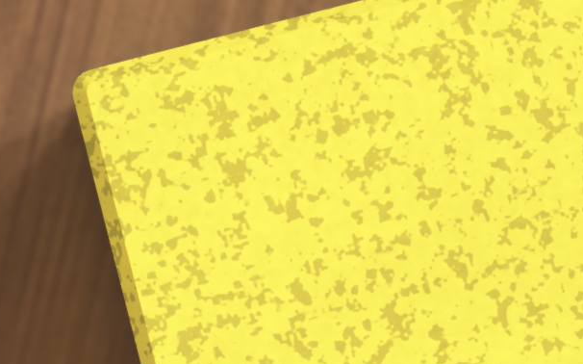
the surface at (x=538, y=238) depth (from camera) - 75 cm
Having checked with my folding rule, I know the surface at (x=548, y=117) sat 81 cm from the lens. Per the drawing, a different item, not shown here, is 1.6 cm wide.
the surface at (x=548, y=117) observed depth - 81 cm
